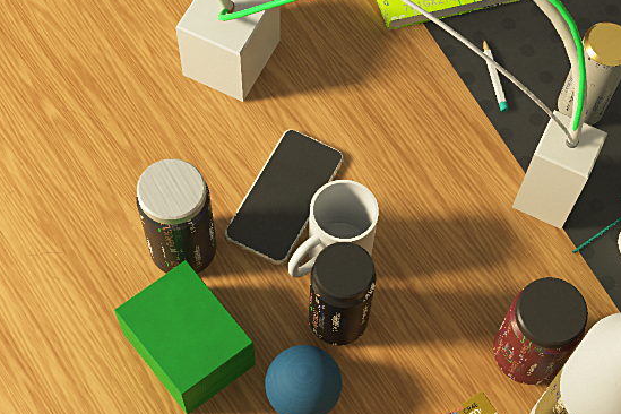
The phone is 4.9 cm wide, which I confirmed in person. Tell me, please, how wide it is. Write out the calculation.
Real size ≈ 4.9 cm (given)
No estimate is needed, so the answer is 4.9 cm.
